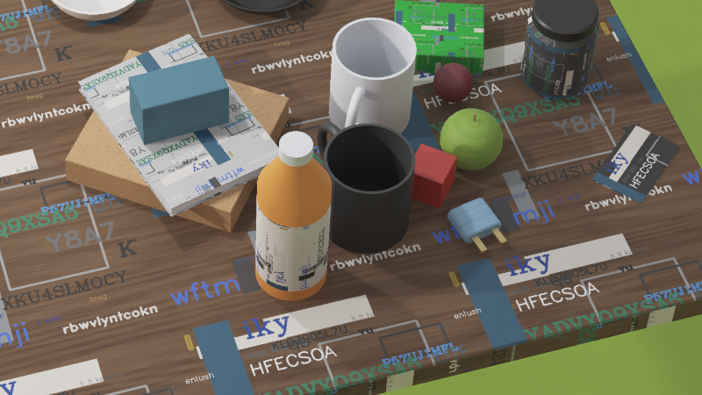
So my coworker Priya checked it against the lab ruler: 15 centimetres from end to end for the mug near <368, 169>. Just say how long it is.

15 centimetres

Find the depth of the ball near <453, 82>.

272 centimetres

